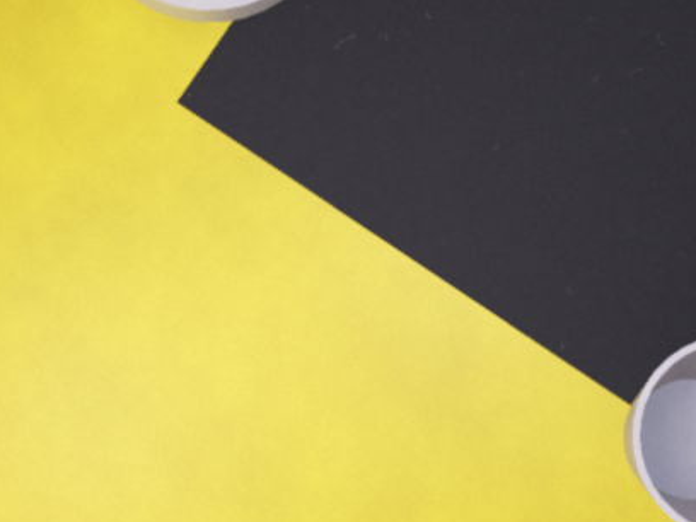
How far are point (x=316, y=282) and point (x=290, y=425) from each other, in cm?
6.8
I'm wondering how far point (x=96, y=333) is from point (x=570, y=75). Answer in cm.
25.7
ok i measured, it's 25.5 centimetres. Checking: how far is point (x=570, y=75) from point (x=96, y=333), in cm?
25.5
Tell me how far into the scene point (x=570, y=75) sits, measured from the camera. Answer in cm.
91.4
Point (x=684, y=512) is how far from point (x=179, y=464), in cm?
22.7
